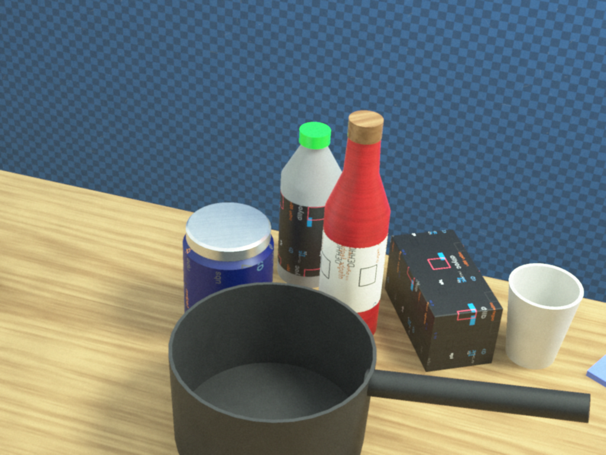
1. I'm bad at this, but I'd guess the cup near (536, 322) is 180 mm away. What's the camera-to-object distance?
890 mm
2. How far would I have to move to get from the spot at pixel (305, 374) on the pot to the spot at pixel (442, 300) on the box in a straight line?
143 mm
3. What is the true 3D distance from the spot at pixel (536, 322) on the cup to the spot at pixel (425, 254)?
130 mm
